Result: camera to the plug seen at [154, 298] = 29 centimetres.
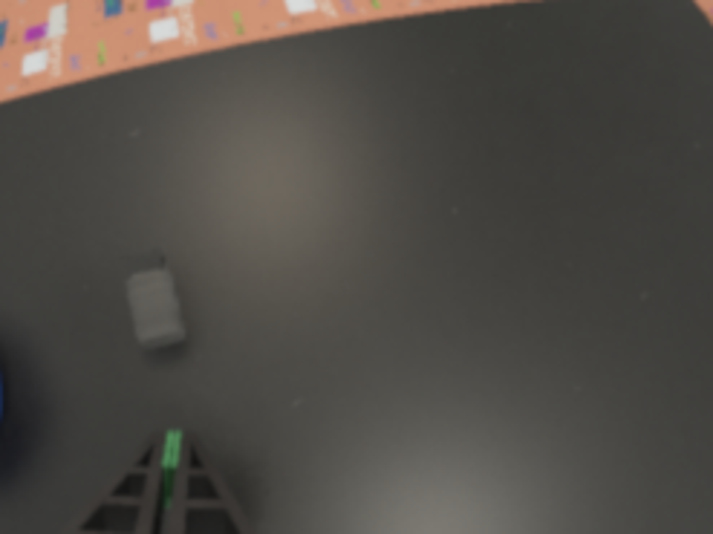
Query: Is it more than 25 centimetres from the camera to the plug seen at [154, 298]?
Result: yep
